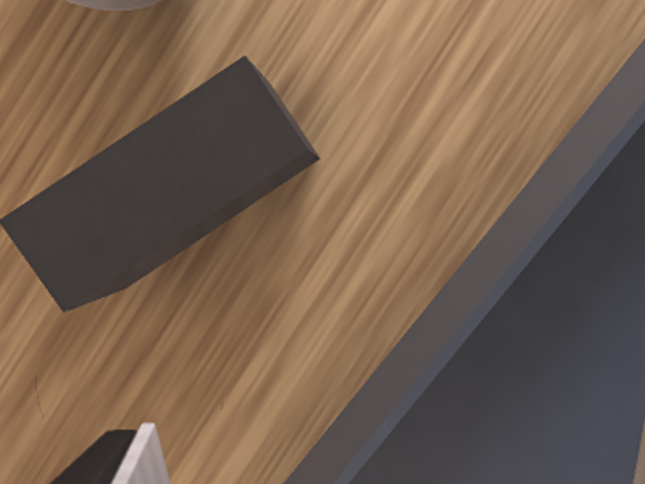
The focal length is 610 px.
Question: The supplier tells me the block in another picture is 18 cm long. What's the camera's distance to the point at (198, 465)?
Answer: 18.9 cm.

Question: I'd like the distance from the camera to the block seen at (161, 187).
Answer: 14.6 cm.

